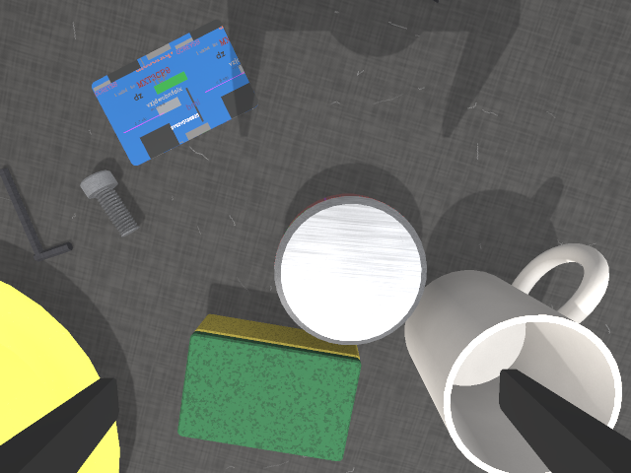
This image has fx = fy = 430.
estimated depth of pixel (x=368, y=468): 28.8cm.
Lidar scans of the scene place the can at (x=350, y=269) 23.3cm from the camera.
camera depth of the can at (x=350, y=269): 23.3cm.
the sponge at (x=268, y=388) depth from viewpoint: 24.2cm.
